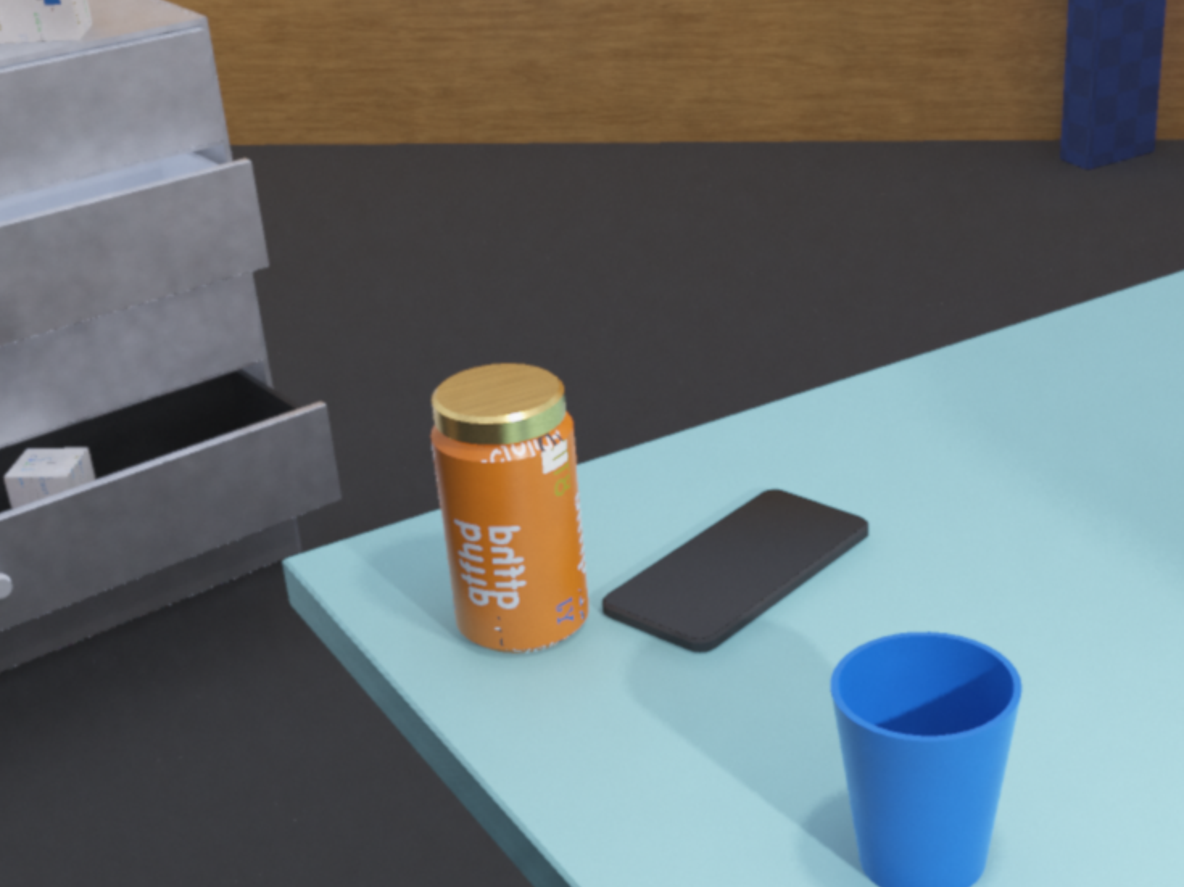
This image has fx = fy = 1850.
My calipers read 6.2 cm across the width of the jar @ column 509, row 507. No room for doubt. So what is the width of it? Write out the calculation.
Physical size = 6.2 cm (your figure)
No estimate is needed, so the answer is 6.2 cm.
